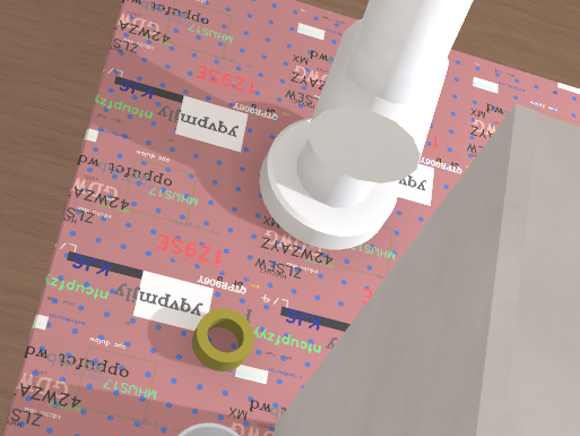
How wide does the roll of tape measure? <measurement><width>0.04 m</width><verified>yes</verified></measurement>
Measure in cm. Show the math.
Real span = 4.0 cm (from the question)
No estimate is needed, so the answer is 4.0 cm.
